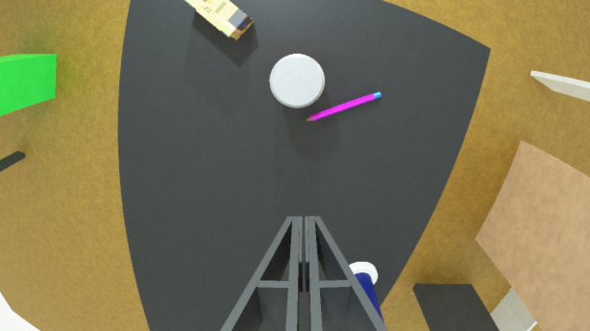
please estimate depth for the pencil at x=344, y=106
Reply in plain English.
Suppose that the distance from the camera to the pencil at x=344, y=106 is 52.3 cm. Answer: The z-distance from the camera to the pencil at x=344, y=106 is 52.3 cm.
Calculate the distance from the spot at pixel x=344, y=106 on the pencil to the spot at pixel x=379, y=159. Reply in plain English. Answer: Going straight from the spot at pixel x=344, y=106 on the pencil to the spot at pixel x=379, y=159 covers 14.6 cm.
